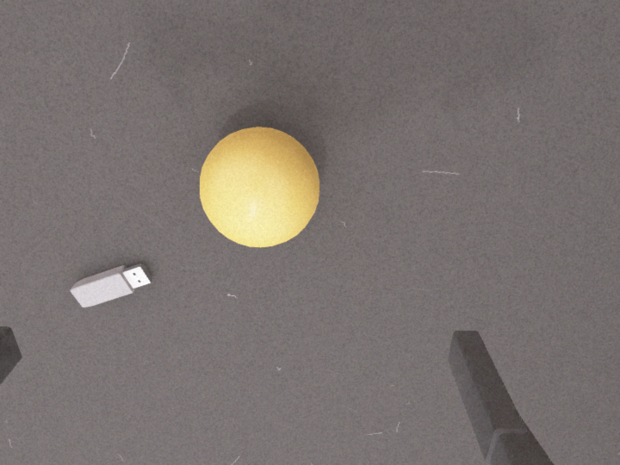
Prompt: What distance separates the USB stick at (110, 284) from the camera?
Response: The USB stick at (110, 284) sits about 26.2 centimeters away.

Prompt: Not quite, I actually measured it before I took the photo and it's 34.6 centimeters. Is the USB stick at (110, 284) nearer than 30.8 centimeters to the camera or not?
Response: No

